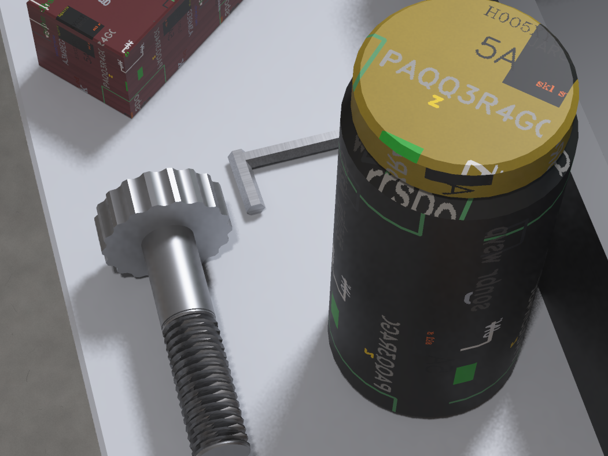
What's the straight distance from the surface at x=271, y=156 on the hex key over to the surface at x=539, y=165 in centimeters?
approximately 18.9 cm
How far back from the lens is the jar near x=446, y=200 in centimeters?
approximately 43 cm
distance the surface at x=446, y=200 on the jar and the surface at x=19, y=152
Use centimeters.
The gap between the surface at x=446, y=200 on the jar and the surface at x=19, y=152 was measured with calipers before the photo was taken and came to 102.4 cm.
102.4 cm
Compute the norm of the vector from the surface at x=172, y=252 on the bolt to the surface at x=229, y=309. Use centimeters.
approximately 3.9 cm
